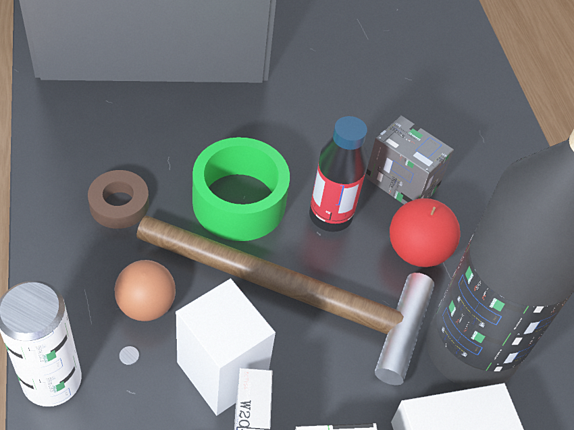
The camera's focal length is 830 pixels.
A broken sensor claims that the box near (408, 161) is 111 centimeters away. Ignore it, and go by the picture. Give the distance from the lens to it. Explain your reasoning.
Real size ≈ 8.6 cm
Edge pixels: (374, 141), (440, 184)
Size in the image = √((440 - 374)² + (184 - 141)²) = 79 px
Distance from the camera = focal length × real size / size in the image = 830 × 8.6 / 79 = 90.4 cm
